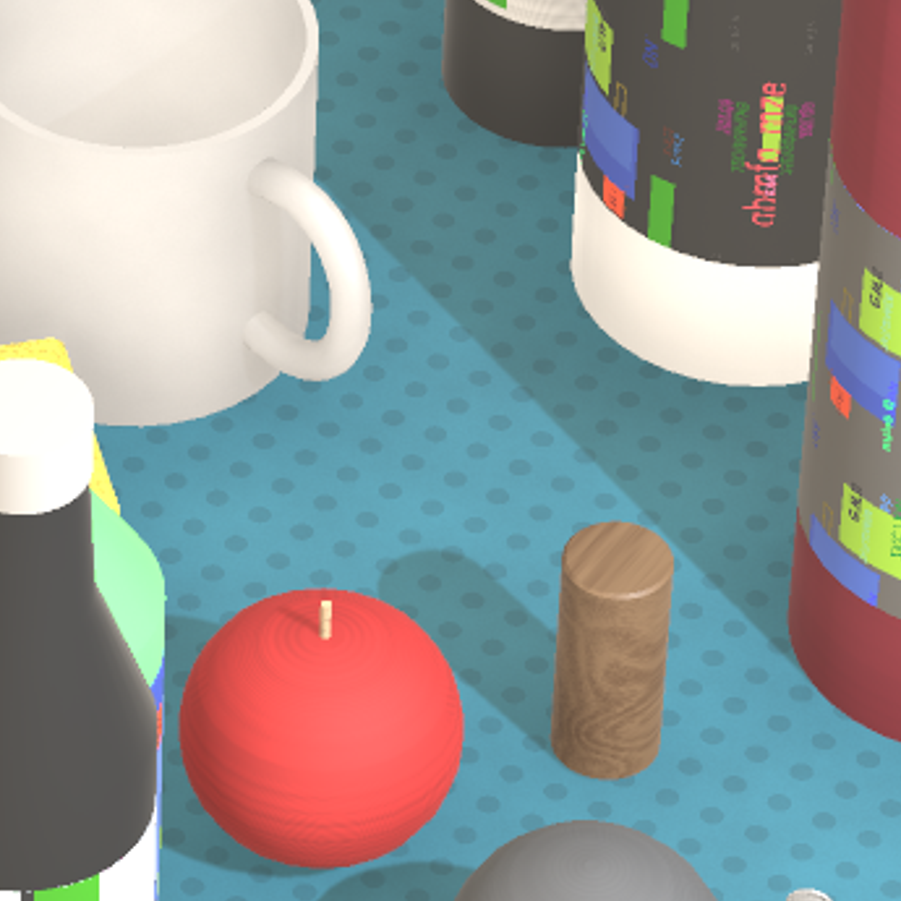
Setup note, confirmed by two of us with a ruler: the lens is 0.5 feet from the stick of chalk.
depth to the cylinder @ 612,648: 6.8 feet.
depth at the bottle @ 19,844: 6.3 feet.
